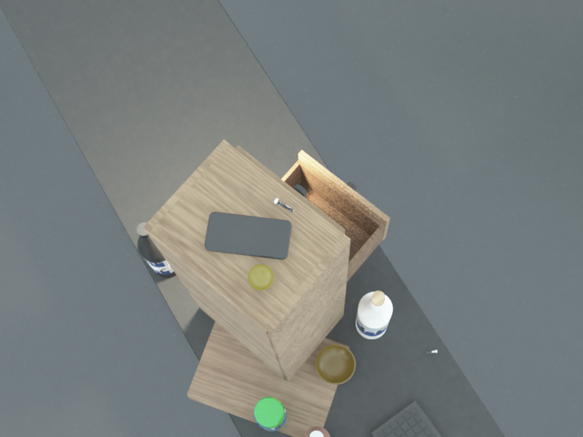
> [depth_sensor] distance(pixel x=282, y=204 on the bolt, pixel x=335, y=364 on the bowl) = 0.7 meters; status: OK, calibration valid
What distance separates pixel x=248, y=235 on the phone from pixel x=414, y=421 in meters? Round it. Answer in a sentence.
The vector from pixel x=248, y=235 on the phone to pixel x=414, y=421 has a length of 0.8 meters.
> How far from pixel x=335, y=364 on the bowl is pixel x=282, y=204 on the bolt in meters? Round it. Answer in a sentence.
Pixel x=282, y=204 on the bolt and pixel x=335, y=364 on the bowl are 0.7 meters apart.
